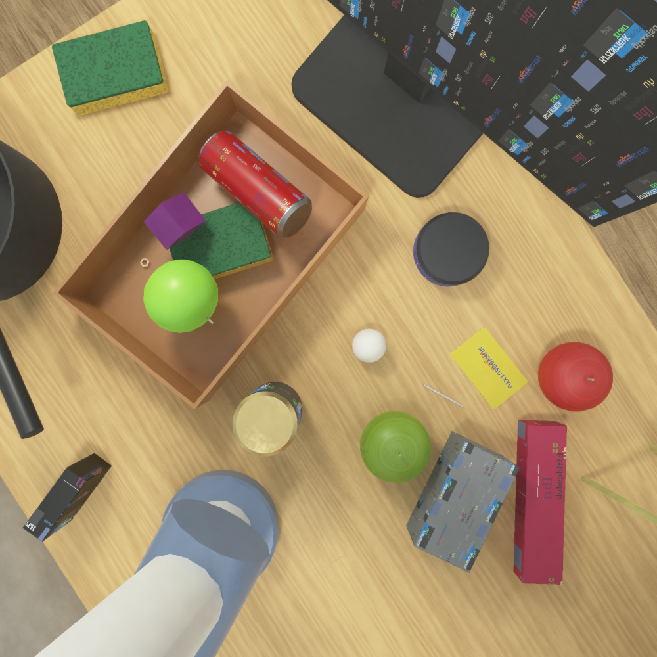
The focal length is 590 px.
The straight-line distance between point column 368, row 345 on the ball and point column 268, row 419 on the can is 153 mm.
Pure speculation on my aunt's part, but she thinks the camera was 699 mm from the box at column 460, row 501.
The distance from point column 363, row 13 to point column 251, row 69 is 176 mm.
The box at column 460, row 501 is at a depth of 647 mm.
